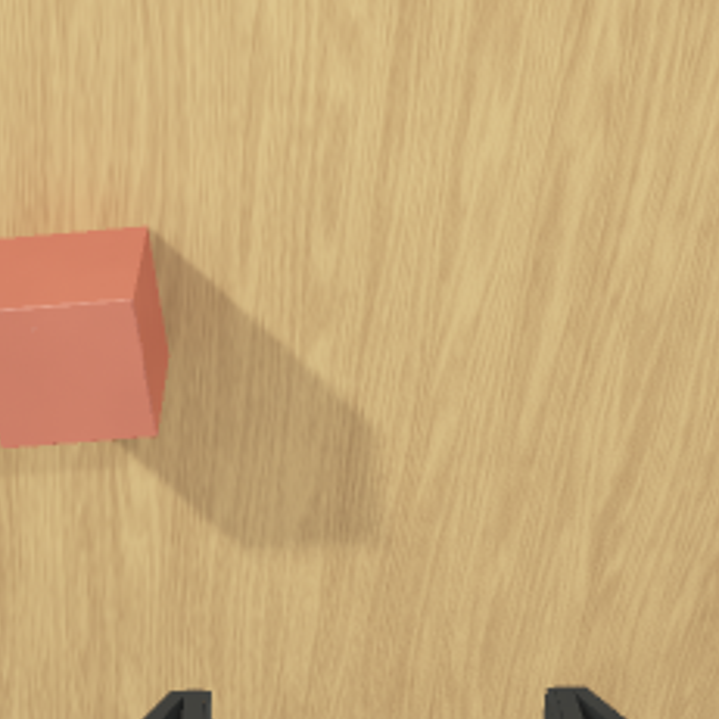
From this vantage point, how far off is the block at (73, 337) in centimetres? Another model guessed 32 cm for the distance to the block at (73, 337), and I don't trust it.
40.9 cm.
